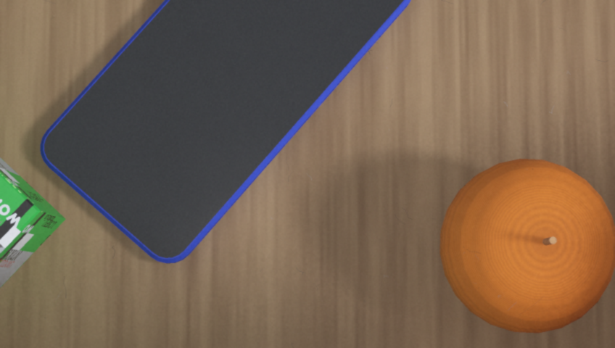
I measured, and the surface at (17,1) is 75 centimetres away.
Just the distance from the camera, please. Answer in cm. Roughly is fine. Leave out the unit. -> 75
